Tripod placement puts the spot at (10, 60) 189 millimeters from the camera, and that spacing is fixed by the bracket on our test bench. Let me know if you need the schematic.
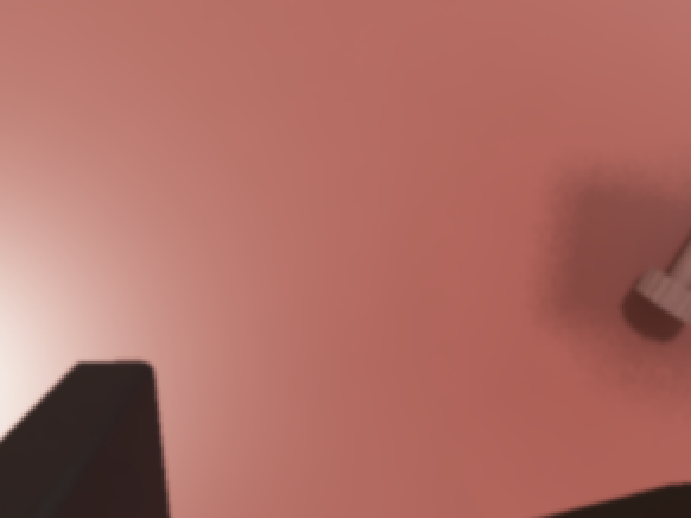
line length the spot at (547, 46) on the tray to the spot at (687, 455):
61 millimeters
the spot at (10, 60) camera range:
189 millimeters
